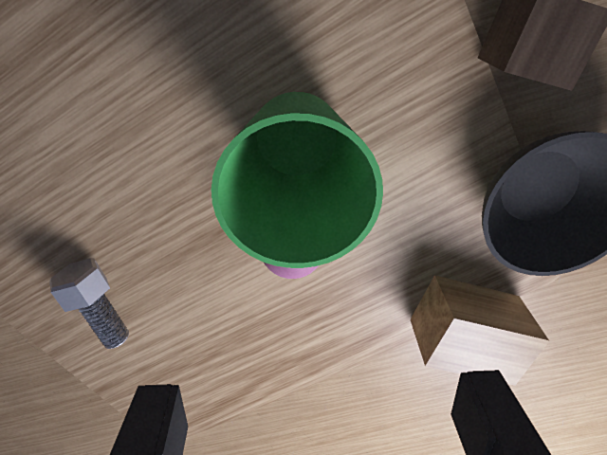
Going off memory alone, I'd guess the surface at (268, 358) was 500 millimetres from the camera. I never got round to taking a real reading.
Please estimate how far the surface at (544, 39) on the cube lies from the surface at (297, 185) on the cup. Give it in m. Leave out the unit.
0.147
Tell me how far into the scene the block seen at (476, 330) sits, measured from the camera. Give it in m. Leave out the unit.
0.295
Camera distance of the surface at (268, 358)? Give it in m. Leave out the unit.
0.37
